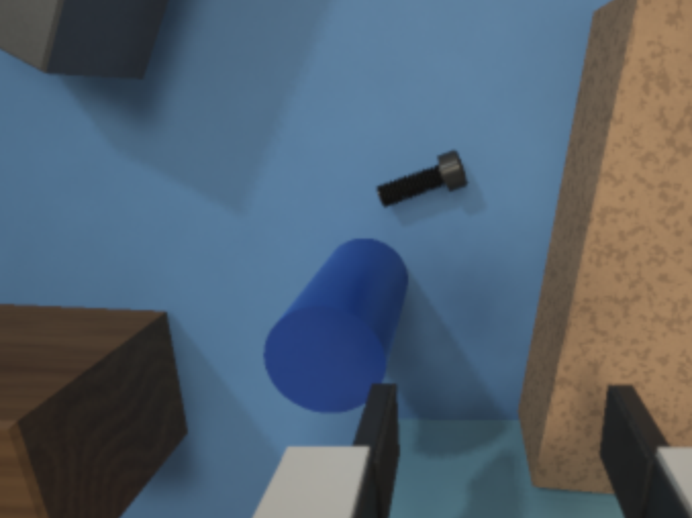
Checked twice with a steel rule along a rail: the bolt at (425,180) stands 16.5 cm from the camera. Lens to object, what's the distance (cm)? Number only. 16.5
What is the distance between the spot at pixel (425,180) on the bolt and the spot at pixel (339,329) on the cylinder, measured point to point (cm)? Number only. 6.4
